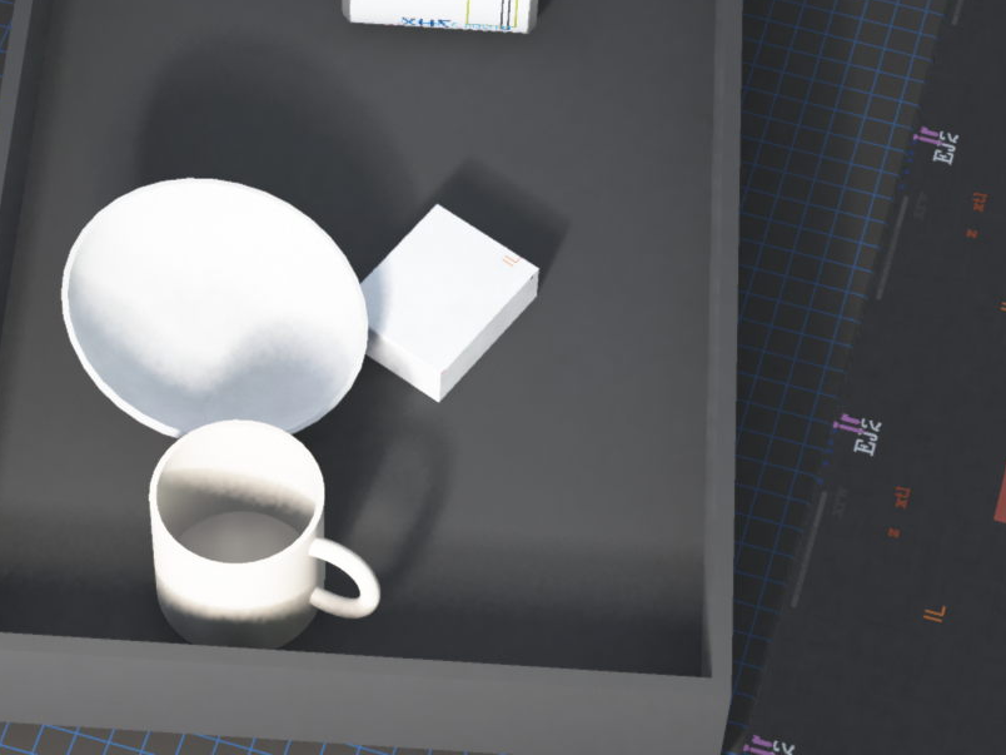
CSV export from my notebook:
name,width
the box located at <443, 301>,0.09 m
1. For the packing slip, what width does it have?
0.09 m
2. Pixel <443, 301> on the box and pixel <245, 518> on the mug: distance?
0.16 m
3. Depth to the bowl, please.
1.89 m
